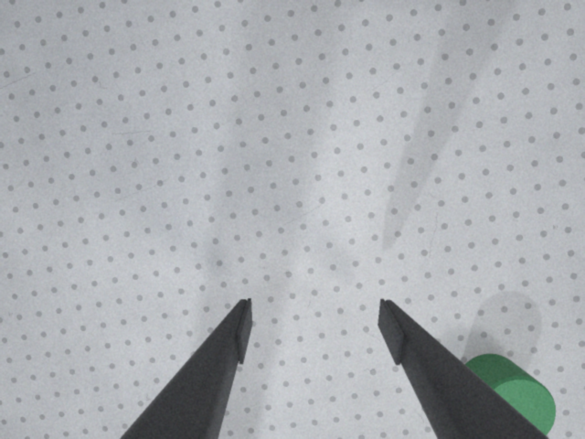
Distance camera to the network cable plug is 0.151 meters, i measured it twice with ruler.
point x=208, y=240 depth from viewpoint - 0.153 meters
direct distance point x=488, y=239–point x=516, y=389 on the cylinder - 0.074 meters
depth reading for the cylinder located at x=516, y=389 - 0.128 meters
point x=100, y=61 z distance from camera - 0.15 meters
